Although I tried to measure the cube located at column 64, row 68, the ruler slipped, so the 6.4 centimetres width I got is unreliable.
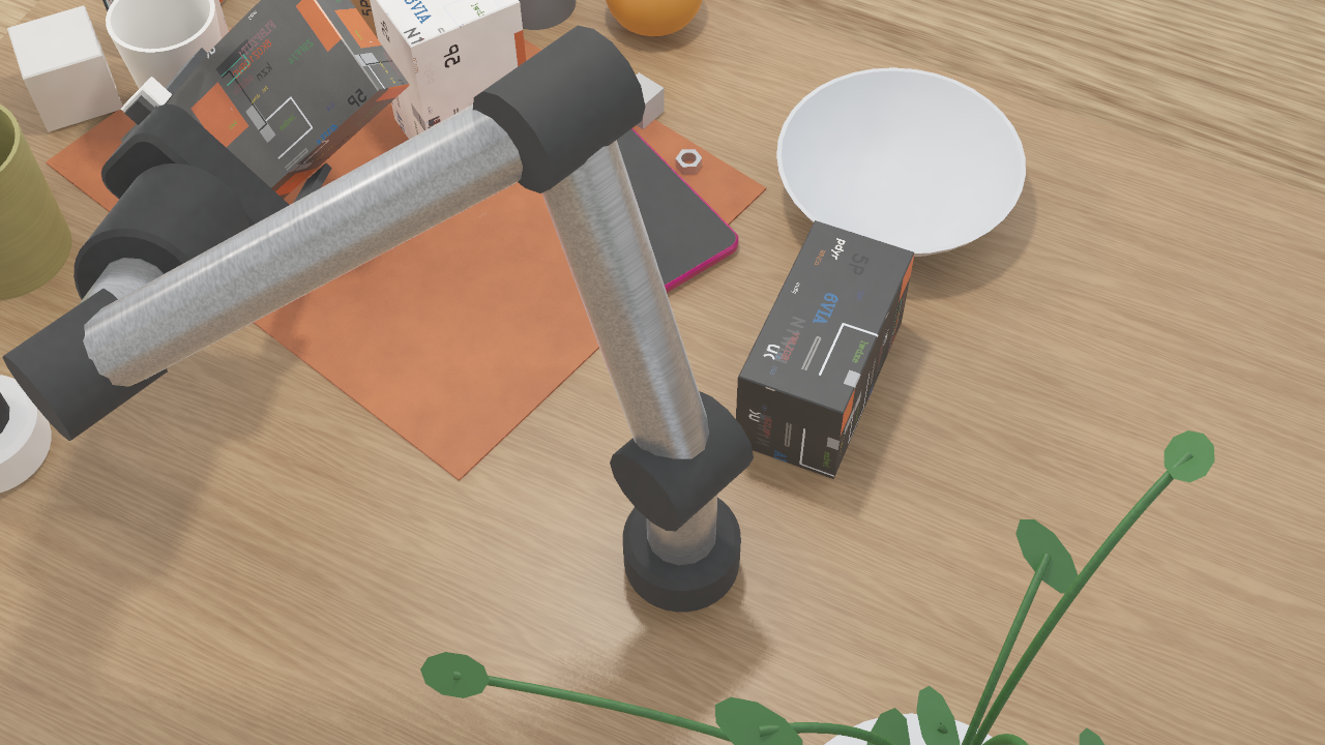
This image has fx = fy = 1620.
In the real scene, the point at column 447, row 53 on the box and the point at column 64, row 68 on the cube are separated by 28.4 centimetres, point to point.
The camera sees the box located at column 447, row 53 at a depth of 105.4 centimetres.
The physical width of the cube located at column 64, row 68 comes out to 5.6 centimetres.
